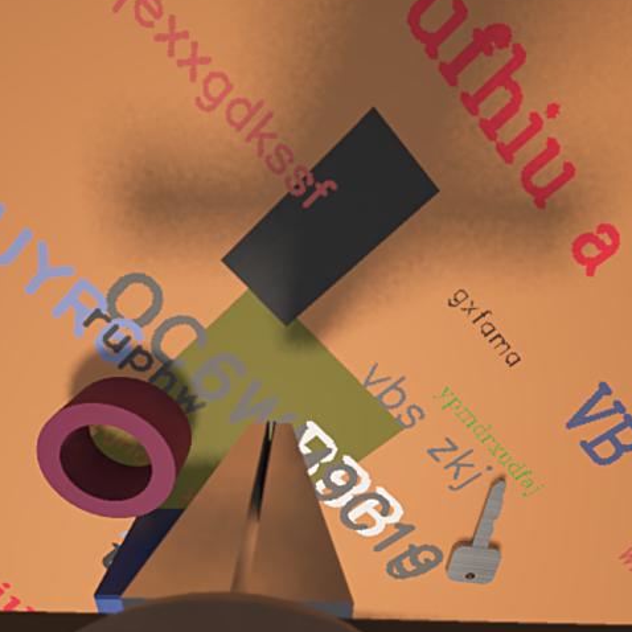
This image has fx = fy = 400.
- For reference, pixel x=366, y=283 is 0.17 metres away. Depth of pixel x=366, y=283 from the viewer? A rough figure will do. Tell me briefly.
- 0.17 metres.
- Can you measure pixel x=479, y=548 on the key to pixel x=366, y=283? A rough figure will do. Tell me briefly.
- Straight line: 0.16 metres.
